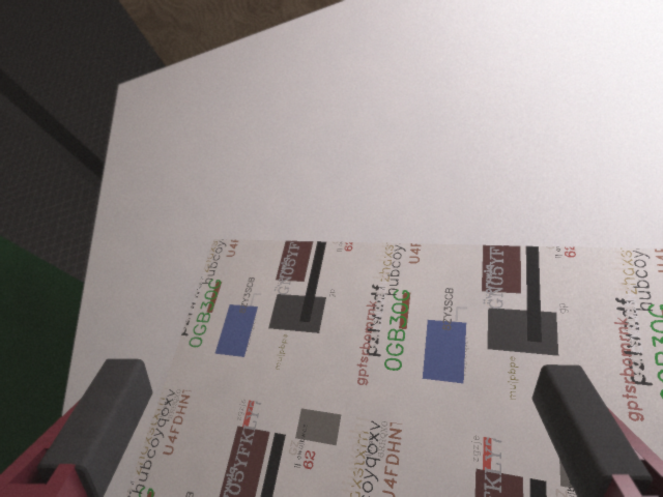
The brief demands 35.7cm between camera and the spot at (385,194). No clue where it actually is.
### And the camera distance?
The spot at (385,194) sits 28.2cm from the camera.

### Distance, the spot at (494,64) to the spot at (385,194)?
Straight-line distance, the spot at (494,64) to the spot at (385,194): 12.5cm.

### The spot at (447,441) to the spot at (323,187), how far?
Between the spot at (447,441) and the spot at (323,187), the distance is 17cm.

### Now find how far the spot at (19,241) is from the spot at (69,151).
A string stretched from the spot at (69,151) to the spot at (19,241) would measure 45.3cm.

